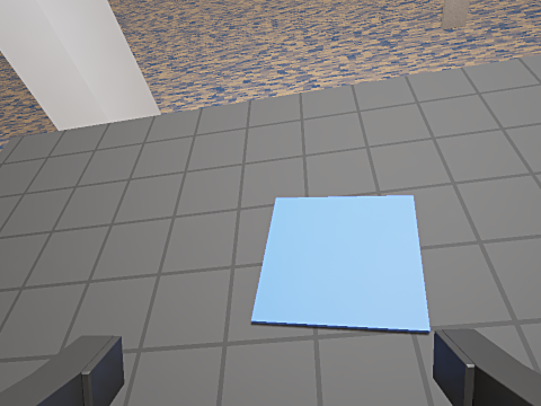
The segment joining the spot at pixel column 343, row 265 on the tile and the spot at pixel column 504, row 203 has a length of 0.091 metres.
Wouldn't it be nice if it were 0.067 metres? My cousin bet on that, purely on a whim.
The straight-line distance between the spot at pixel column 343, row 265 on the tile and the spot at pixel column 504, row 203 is 0.091 metres.
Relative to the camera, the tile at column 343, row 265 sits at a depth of 0.185 metres.
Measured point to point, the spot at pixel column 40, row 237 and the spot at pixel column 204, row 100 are 2.042 metres apart.
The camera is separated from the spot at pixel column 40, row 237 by 0.246 metres.
